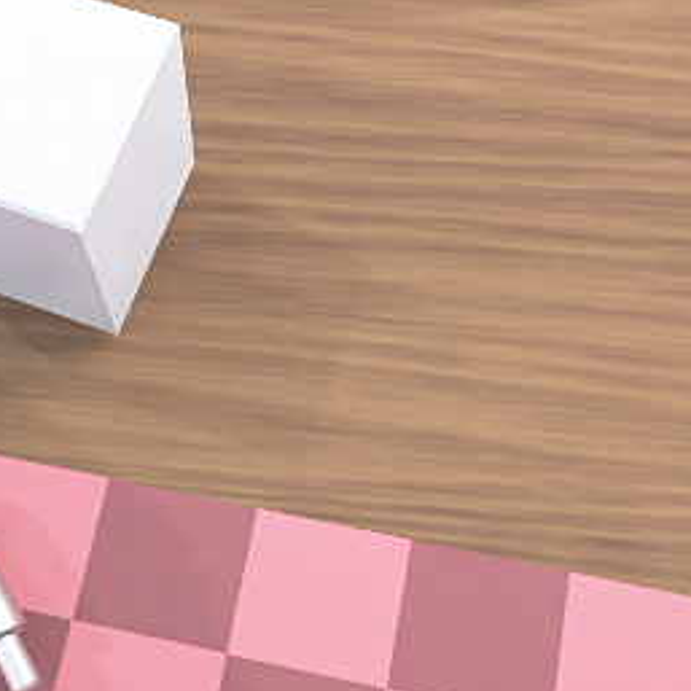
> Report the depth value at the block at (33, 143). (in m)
0.156
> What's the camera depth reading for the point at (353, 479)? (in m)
0.183
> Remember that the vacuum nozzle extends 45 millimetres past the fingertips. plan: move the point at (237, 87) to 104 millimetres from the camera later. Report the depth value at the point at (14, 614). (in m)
0.159
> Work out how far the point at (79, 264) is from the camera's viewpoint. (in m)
0.163
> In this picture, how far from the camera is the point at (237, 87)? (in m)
0.216
